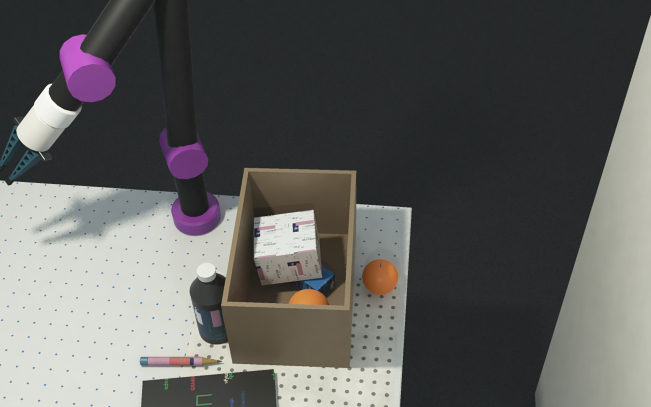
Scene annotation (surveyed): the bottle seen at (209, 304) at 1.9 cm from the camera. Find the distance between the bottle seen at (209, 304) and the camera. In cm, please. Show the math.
1.9 cm can't be right, so I'll go by the picture.
True size ≈ 4.9 cm
Edges: (192, 304), (221, 303)
Apparent size = √((221 - 192)² + (304 - 303)²) = 29 px
Focal length ≈ 870 px
Depth = focal length · true size / apparent size = 870 · 4.9 / 29 = 147.0 cm
